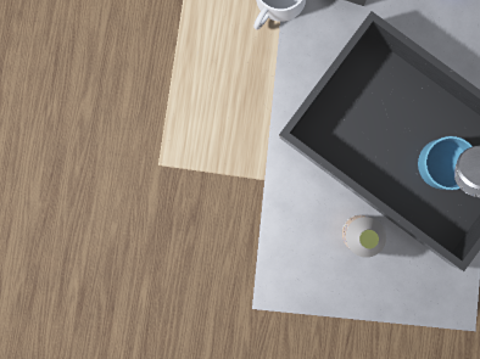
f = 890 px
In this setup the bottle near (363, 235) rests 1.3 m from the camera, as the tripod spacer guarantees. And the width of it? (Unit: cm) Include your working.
Distance from the camera = 130.0 cm (as stated)
Endpoints: (348, 219), (379, 251)
Apparent size = √((379 − 348)² + (251 − 219)²) = 45 px
Physical size = distance from the camera × apparent size / focal length = 130.0 × 45 / 890 = 6.6 cm
